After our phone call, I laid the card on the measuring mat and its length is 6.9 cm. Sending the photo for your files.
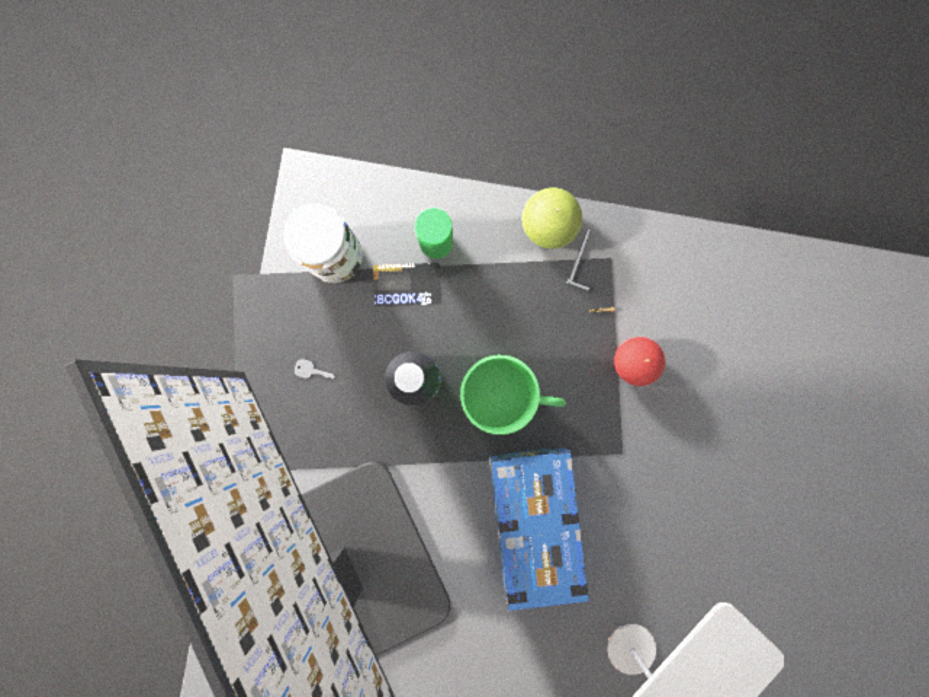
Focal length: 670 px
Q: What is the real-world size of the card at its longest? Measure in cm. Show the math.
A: Real size ≈ 6.9 cm (given)
So the length is 6.9 cm.
